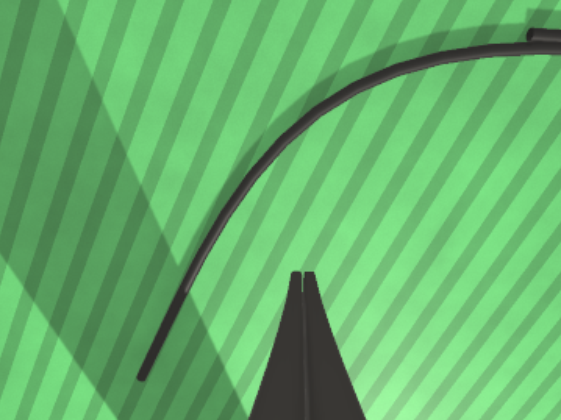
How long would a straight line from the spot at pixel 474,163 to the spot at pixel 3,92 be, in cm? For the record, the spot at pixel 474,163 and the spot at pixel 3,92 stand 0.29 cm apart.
I think there's been a mix-up: it looks like 23.8 cm, not 0.29 cm.
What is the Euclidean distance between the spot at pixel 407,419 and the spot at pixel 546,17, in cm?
Roughly 24.8 cm in a straight line.
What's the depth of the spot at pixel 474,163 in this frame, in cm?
That's 22.4 cm.
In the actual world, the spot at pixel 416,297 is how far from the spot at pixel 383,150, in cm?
Just about 9.2 cm.
